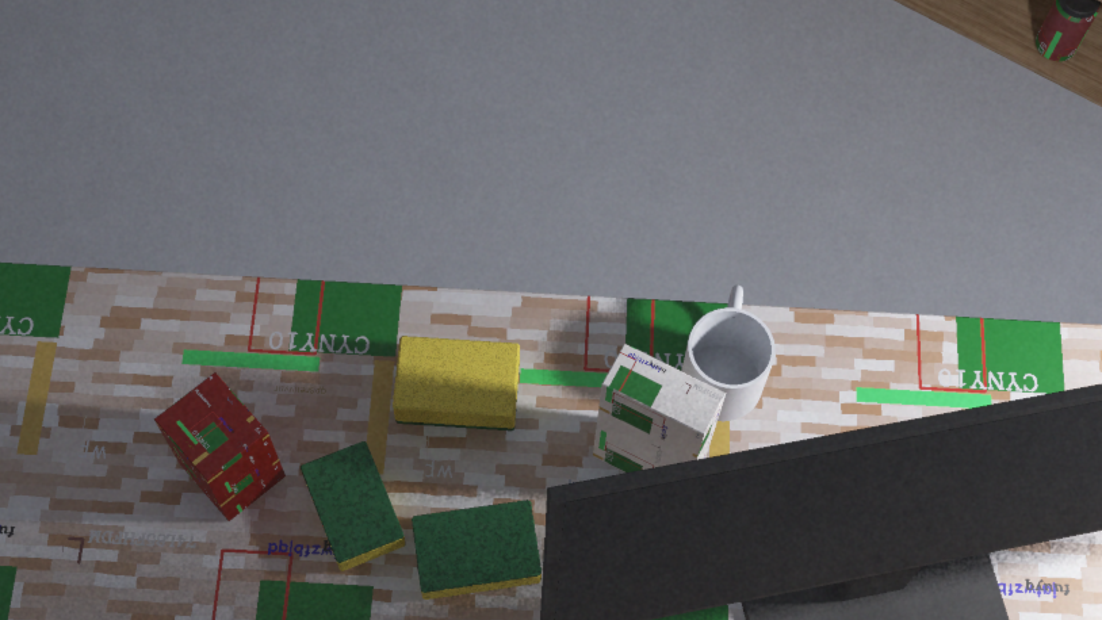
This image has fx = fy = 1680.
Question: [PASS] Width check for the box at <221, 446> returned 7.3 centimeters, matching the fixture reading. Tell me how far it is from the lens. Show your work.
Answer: Actual size = 7.3 cm (from the question)
Edge pixels: (187, 473), (256, 418)
Size in the image = √((256 − 187)² + (473 − 418)²) = 88 px
Depth = focal length × actual size / size in the image = 1680 × 7.3 / 88 = 139.4 cm
